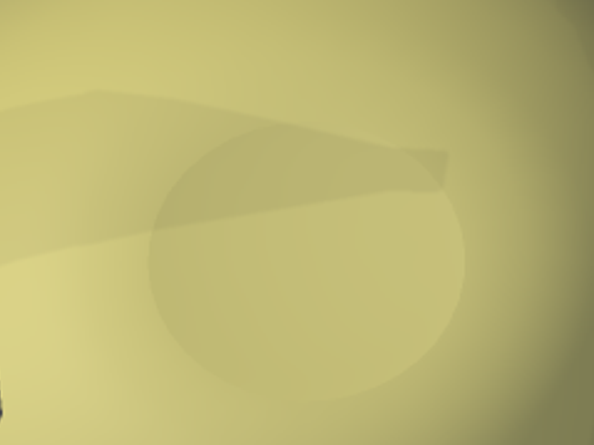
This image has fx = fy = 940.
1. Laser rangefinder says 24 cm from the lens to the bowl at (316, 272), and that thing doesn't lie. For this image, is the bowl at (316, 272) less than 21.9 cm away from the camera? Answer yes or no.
No.
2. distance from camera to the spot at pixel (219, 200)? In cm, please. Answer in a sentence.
It's 23.1 cm away.
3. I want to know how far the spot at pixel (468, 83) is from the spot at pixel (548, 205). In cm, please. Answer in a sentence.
It comes to 3.8 cm.
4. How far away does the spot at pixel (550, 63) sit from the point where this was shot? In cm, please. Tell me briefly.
19.4 cm.
